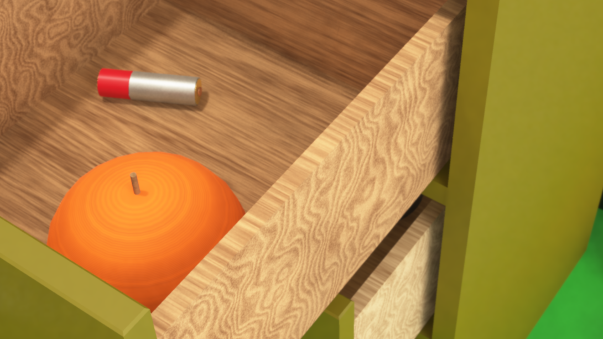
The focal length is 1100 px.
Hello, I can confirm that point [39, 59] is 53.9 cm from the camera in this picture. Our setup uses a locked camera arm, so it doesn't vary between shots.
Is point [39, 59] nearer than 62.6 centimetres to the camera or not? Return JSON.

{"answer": true}

